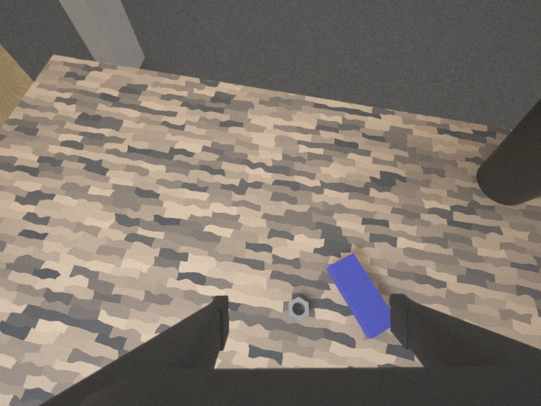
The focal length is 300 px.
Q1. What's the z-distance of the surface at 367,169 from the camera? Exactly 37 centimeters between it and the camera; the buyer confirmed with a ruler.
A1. It's 37 centimeters, as stated.

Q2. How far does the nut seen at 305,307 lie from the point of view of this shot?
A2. 29 centimeters from the camera.

